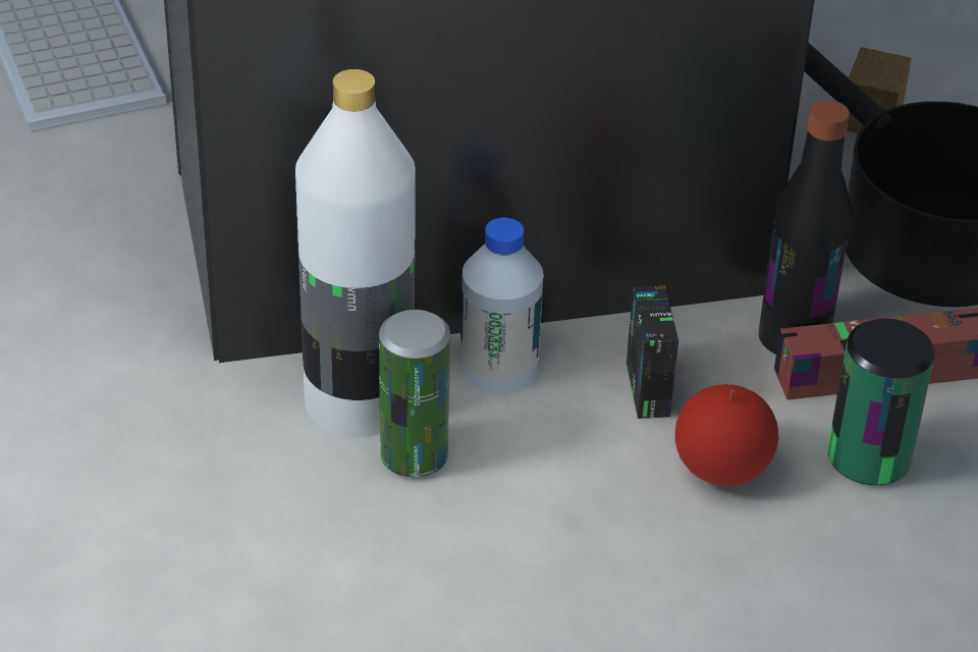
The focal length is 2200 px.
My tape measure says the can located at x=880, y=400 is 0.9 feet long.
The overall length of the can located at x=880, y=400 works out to 0.9 feet.
